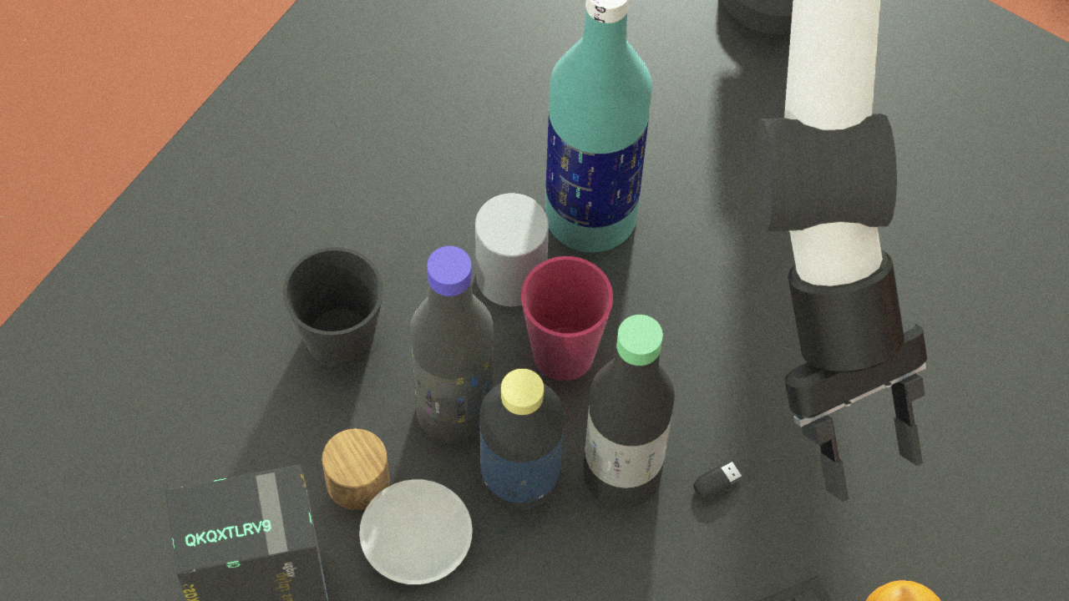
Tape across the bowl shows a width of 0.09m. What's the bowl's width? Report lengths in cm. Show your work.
Actual size = 9.0 cm (given)
There's nothing to calculate: the width is 9.0 cm.
